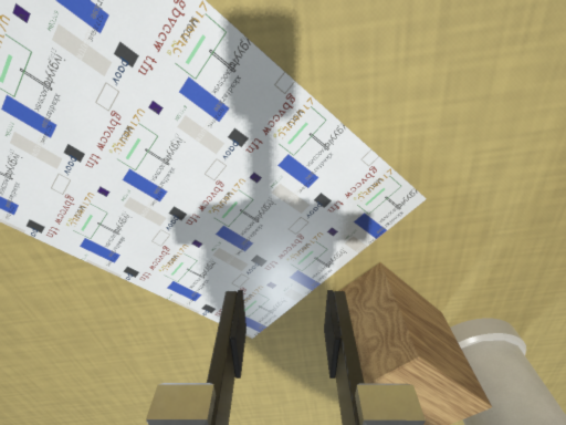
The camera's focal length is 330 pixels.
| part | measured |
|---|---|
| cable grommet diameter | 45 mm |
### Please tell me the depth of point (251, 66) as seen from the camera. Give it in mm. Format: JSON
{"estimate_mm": 185}

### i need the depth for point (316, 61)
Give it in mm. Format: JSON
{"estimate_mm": 184}

